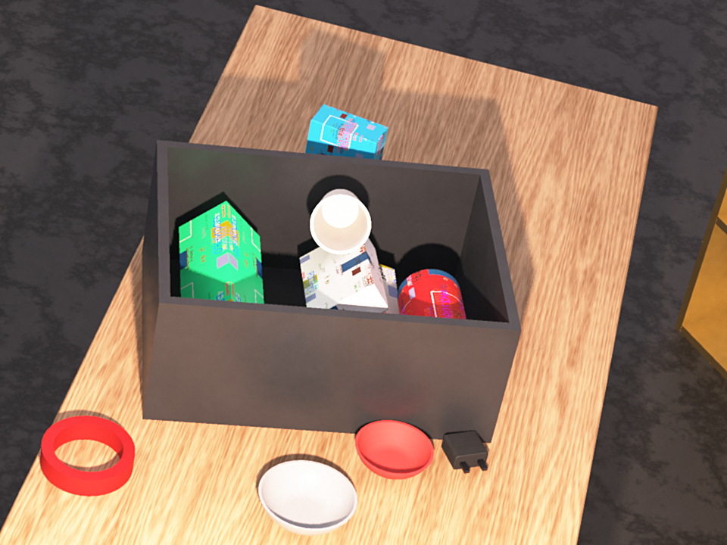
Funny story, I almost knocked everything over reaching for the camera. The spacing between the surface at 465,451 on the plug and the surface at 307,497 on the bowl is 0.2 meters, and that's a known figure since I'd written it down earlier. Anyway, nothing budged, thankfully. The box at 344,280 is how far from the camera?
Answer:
2.63 meters
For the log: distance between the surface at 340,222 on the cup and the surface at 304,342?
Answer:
0.25 meters
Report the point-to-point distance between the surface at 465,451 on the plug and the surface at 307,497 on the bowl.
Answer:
0.2 meters
